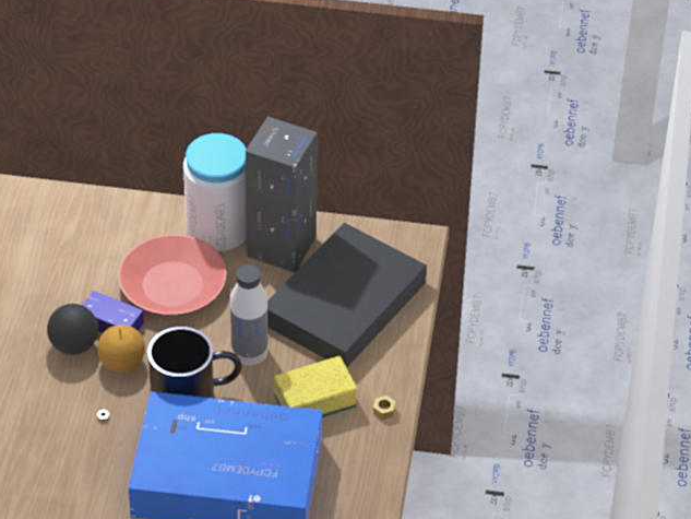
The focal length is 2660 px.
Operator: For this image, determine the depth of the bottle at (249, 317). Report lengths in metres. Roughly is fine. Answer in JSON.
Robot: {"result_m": 3.4}
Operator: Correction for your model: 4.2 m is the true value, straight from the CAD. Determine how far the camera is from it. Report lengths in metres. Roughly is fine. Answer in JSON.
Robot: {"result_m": 4.2}
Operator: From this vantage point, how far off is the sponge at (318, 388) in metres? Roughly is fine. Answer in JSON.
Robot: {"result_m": 4.2}
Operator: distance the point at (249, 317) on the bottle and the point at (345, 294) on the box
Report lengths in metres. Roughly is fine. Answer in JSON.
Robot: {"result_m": 0.2}
